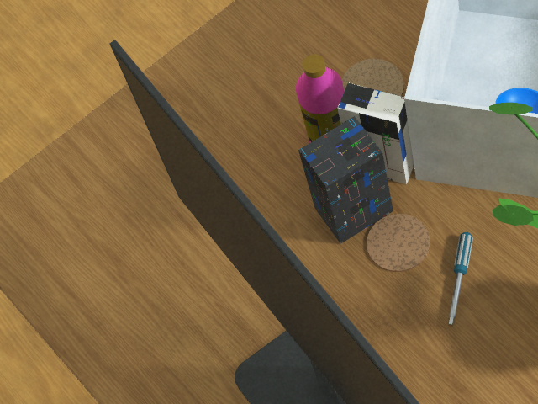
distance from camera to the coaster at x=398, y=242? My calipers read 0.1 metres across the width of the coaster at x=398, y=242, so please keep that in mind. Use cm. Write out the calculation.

Actual span ≈ 10.0 cm (as stated)
Endpoints: (366, 242), (429, 242)
Span in pixels = 429 - 366 = 63 px
Focal length ≈ 1490 px
Depth = focal length · actual span / span in pixels = 1490 · 10.0 / 63 = 236.5 cm
